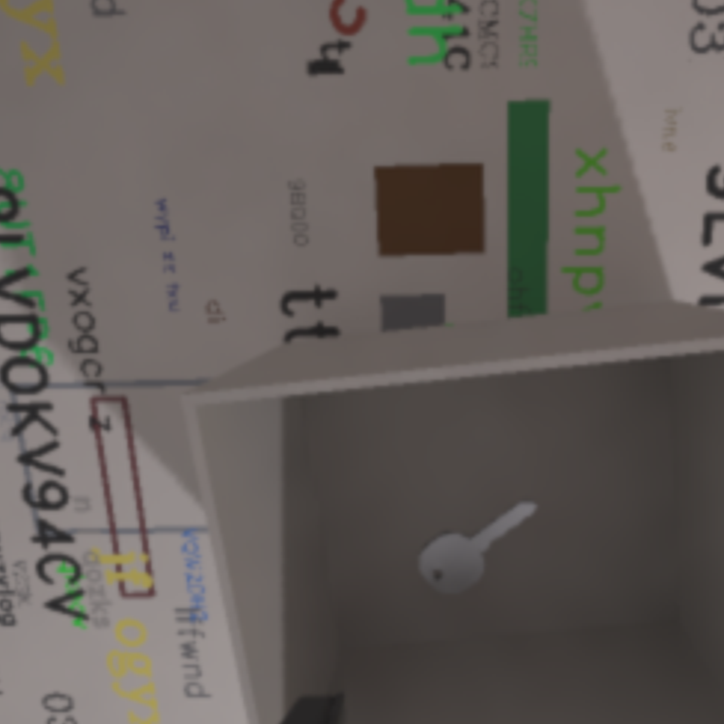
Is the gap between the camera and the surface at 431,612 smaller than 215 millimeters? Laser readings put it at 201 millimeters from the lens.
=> yes
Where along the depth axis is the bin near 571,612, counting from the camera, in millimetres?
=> 194 millimeters
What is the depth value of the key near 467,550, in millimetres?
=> 194 millimeters
